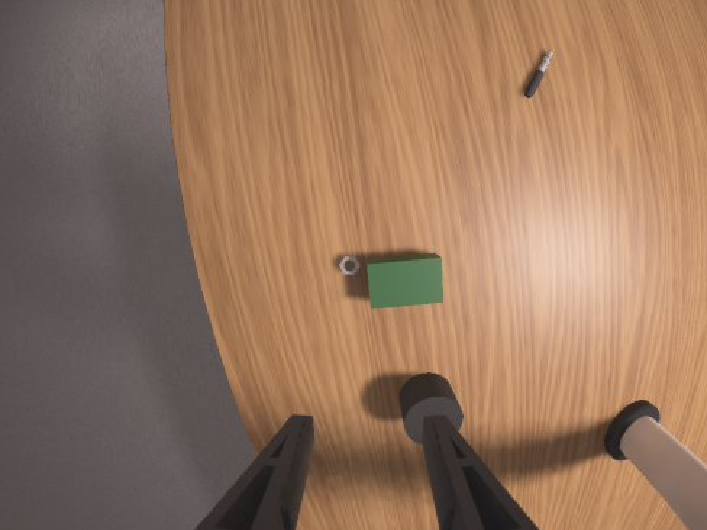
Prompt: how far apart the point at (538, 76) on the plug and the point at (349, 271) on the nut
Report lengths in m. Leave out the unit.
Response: 0.261

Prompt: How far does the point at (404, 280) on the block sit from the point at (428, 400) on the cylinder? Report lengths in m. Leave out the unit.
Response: 0.108

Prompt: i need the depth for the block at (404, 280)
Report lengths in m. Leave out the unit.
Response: 0.302

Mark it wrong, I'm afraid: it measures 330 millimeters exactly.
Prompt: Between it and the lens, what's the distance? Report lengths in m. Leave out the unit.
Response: 0.33

